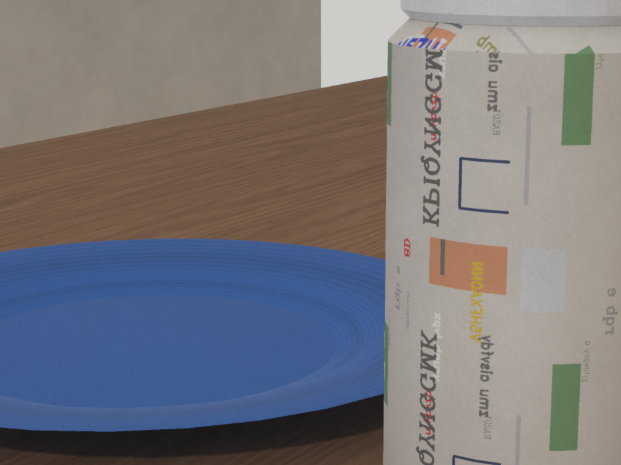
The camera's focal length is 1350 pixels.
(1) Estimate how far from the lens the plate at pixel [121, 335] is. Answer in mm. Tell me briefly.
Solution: Looks like 437 mm.
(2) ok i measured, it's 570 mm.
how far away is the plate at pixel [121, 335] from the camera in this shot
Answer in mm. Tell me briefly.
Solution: The camera is 570 mm from the plate at pixel [121, 335].
